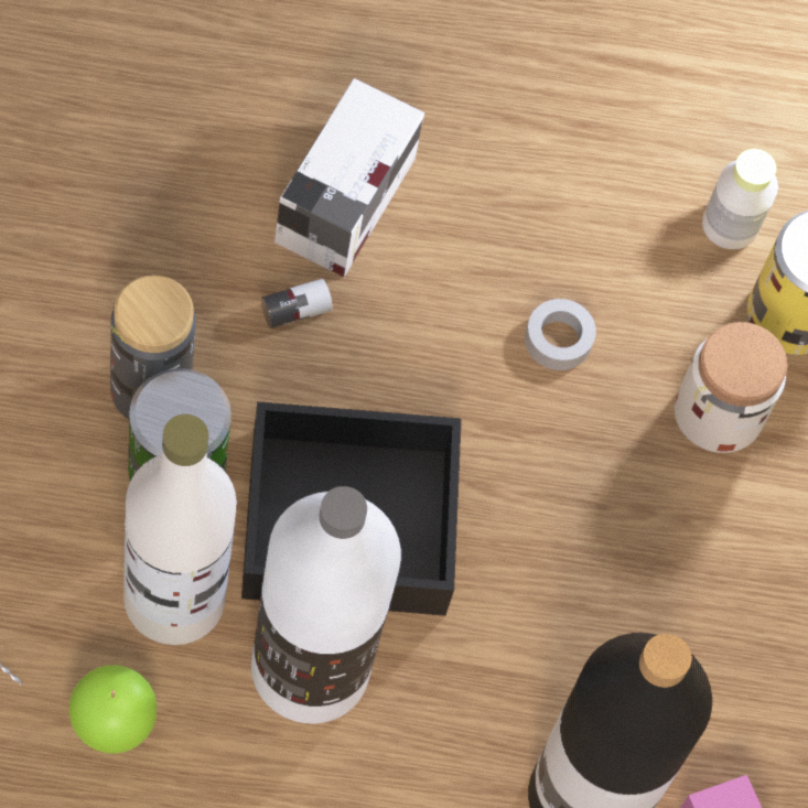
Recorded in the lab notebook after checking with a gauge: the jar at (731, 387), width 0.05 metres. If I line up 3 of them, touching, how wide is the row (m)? 0.15 metres.
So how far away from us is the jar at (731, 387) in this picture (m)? Approx. 1.51 metres.
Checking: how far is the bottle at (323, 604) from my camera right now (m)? Approx. 1.35 metres.
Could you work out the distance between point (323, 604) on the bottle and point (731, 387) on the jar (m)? Approx. 0.3 metres.
